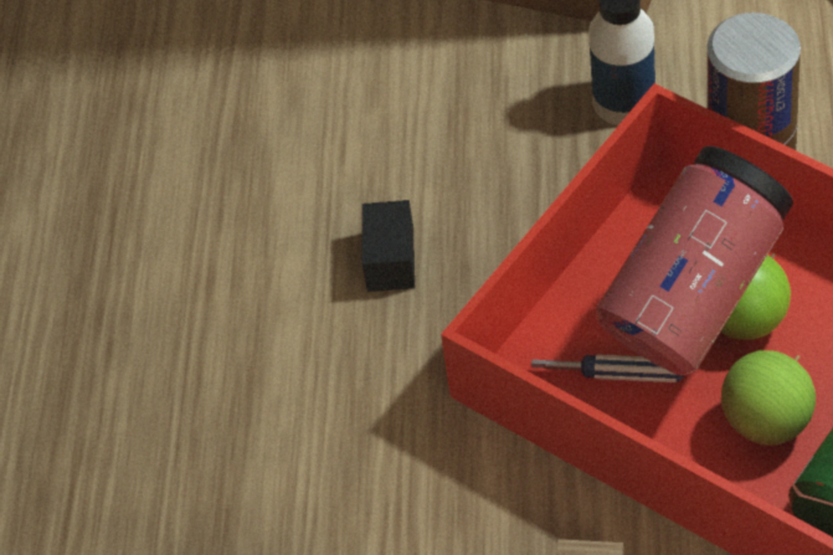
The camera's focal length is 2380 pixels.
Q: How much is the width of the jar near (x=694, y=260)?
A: 0.08 m
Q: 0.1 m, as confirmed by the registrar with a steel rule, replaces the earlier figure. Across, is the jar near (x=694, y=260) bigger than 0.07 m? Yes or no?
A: yes
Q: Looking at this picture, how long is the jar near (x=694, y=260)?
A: 0.19 m
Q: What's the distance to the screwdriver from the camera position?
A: 2.12 m
